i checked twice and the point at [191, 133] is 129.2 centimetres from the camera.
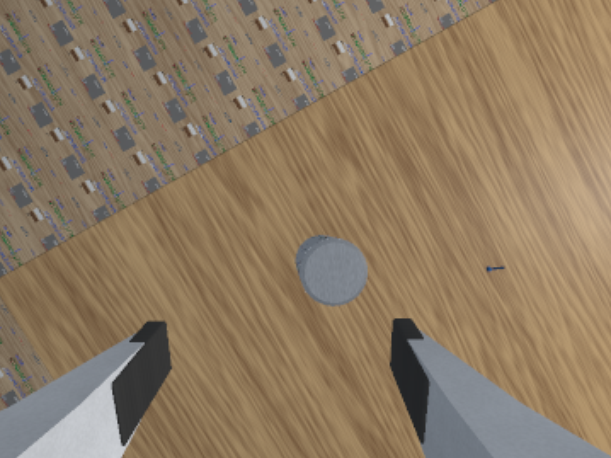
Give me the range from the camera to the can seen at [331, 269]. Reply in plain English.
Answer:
39.7 centimetres.
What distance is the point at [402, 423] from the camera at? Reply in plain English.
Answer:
55.2 centimetres.
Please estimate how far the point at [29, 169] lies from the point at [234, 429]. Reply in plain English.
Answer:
125 centimetres
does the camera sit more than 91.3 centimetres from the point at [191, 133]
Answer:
yep
